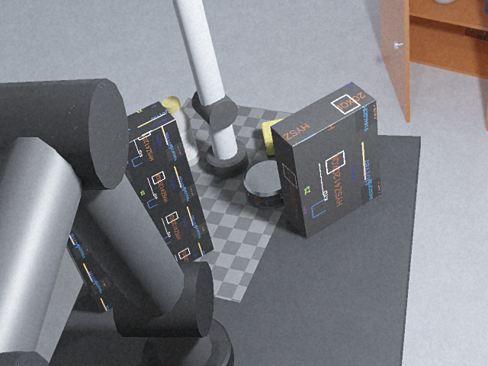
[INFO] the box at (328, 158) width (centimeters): 17.3
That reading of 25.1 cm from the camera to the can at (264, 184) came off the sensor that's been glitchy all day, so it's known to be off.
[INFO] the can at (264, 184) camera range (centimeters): 133.3
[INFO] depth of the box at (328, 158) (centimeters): 119.8
